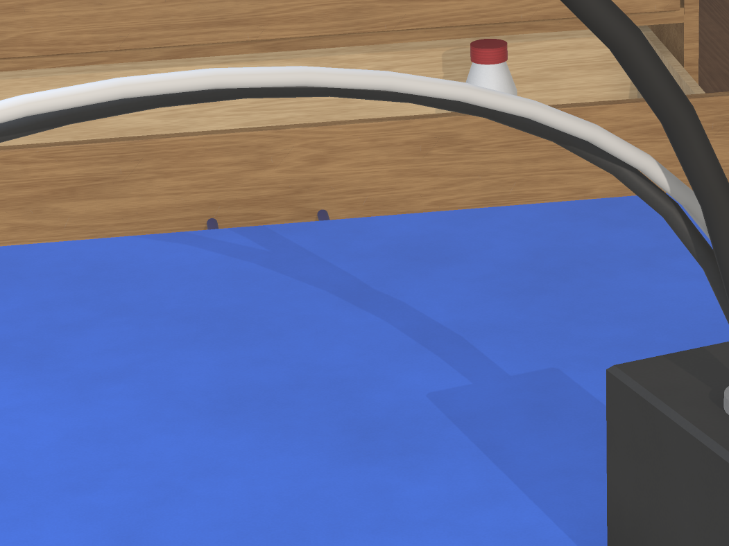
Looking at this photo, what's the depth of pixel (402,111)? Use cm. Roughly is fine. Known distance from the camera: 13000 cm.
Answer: About 215 cm, going by the photo. Is 13000 cm a typo?
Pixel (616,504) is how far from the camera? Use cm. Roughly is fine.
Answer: Approximately 87 cm
